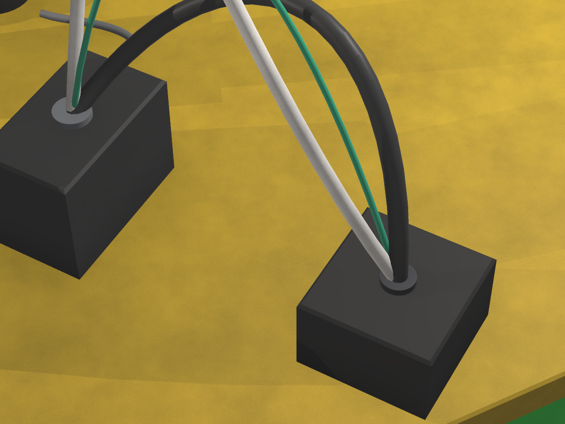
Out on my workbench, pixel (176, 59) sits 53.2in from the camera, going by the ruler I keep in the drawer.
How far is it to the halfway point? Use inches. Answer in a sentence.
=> Going by the figure you gave, it's 26.6in.
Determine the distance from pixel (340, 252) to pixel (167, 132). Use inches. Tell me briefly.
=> 8in
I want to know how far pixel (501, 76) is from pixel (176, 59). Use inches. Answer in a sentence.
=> It comes to 11.6in.
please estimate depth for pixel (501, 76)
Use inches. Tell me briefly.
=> Depth: 52.5in.
